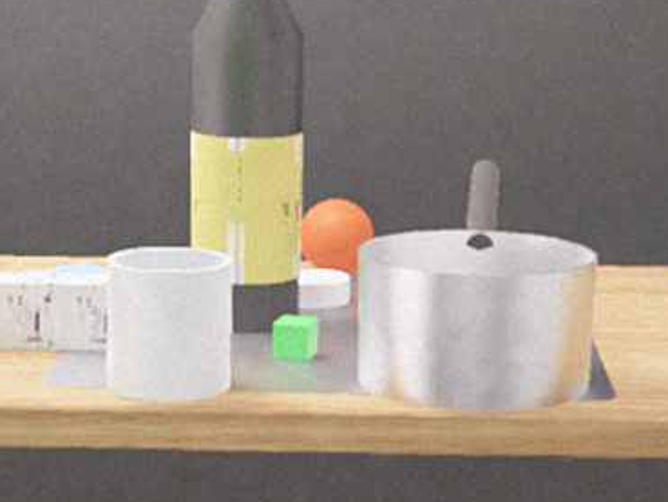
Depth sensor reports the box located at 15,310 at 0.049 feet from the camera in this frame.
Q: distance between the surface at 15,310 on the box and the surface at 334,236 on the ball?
1.2 feet
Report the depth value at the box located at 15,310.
Roughly 5 feet. The 0.049 feet figure must have the wrong number or unit.
